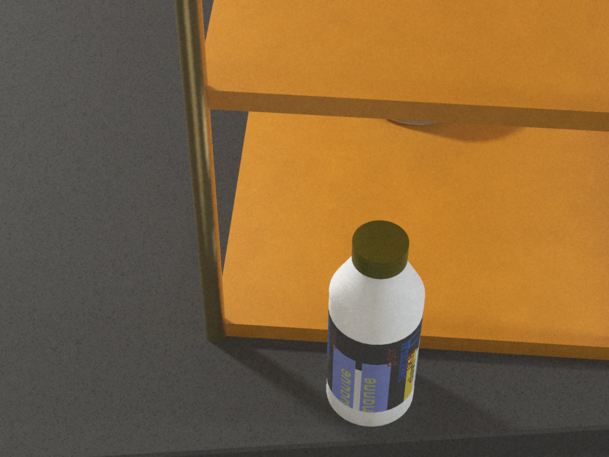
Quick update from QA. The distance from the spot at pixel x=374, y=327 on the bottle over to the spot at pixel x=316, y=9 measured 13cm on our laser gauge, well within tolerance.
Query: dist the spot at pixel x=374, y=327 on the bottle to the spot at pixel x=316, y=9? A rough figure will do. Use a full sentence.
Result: Taking depth into account, the spot at pixel x=374, y=327 on the bottle and the spot at pixel x=316, y=9 are 13cm apart.
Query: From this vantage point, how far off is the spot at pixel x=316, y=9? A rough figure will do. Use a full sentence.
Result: The spot at pixel x=316, y=9 has a depth from the camera of 50cm.
